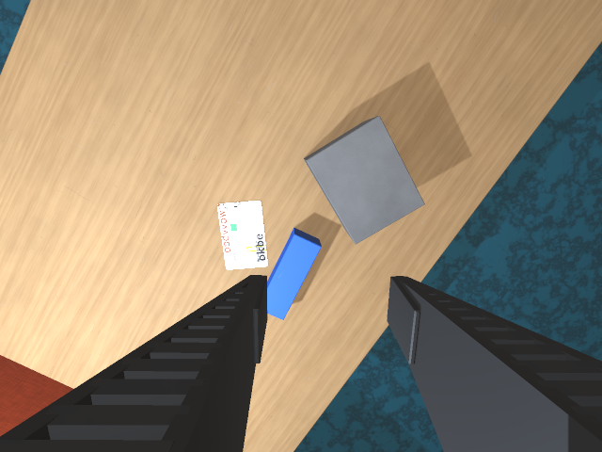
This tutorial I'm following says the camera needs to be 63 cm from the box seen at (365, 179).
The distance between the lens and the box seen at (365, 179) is 33 cm.
